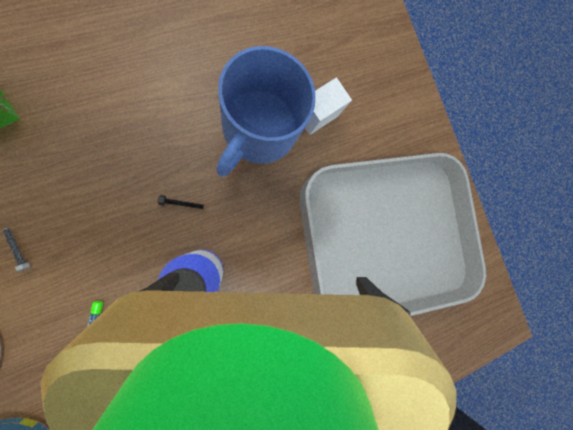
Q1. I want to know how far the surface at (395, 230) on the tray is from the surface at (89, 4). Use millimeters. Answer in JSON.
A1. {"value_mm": 419}

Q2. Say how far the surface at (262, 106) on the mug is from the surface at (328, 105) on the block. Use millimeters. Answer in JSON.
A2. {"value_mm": 75}

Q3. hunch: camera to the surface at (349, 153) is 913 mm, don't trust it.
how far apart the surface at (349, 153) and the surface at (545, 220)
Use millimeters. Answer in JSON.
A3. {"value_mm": 1274}

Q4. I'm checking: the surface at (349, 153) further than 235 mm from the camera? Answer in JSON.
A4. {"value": true}

